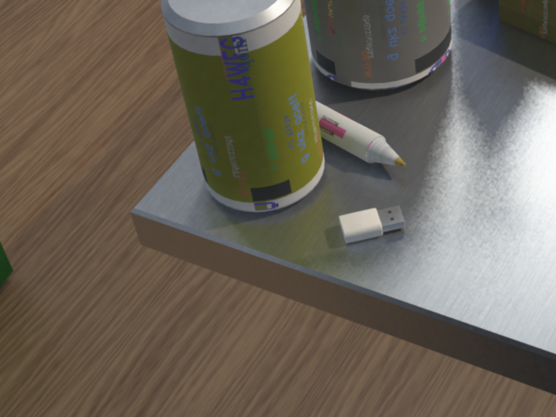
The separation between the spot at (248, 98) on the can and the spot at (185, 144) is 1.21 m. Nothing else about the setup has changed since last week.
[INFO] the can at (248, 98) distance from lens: 0.45 m
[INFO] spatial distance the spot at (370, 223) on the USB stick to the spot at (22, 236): 1.16 m
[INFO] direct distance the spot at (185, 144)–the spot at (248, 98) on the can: 1.21 m
